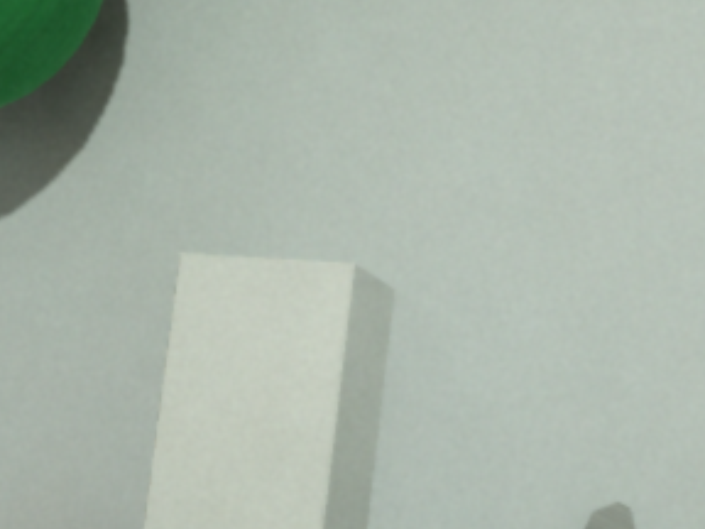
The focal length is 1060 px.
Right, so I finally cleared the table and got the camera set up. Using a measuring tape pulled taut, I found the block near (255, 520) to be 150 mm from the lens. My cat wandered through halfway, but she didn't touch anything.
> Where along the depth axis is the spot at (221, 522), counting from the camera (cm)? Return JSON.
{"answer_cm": 15.2}
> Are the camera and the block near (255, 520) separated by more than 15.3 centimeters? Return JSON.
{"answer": false}
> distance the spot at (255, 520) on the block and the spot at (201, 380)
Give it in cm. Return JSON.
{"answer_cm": 2.2}
